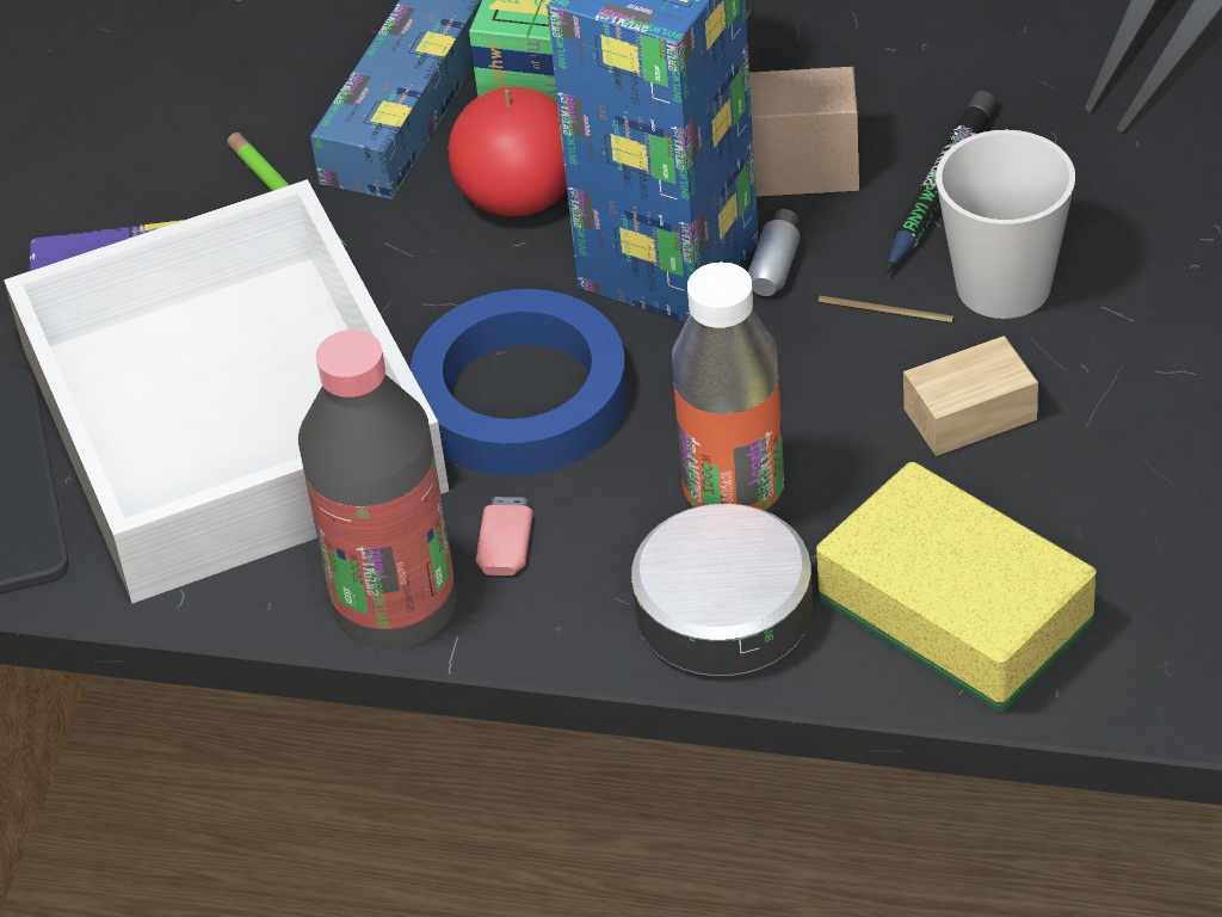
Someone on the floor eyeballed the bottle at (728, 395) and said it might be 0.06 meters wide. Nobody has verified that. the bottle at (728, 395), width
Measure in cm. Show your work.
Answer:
Depth ≈ 159.9 cm
Edges: (675, 394), (778, 388)
Apparent span = sqrt((778 - 675)^2 + (394 - 388)^2) = 103 px
Focal length ≈ 3390 px
Actual span = depth * apparent span / focal length = 159.9 * 103 / 3390 = 4.9 cm
